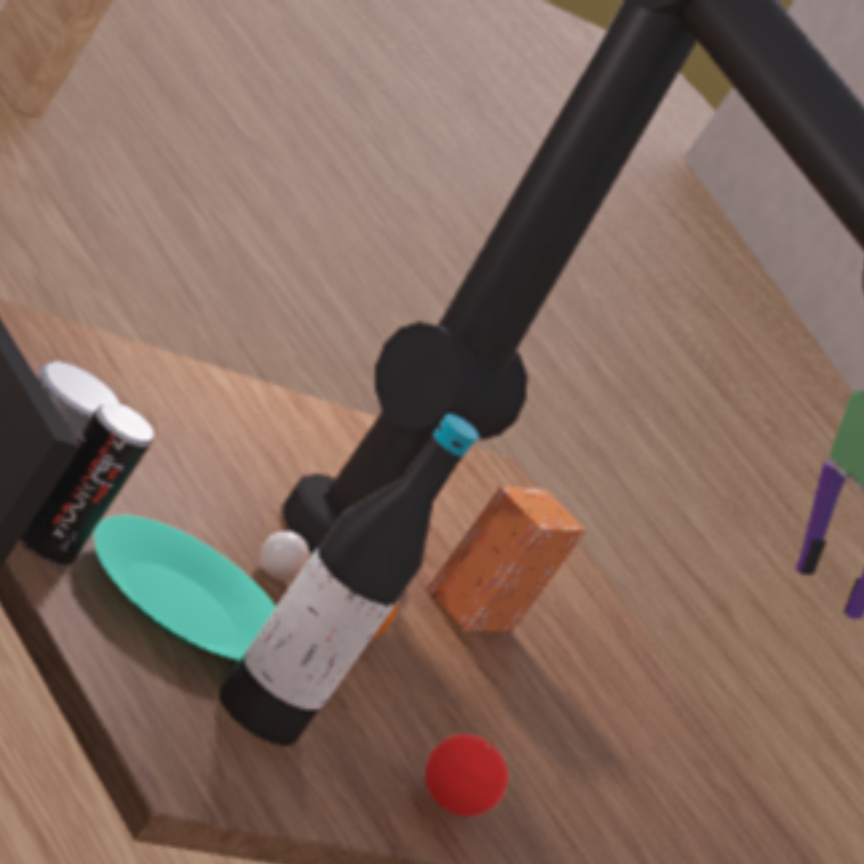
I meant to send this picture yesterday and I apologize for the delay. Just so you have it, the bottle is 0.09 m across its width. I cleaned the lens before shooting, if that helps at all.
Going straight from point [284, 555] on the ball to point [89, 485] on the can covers 0.35 m.
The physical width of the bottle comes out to 0.09 m.
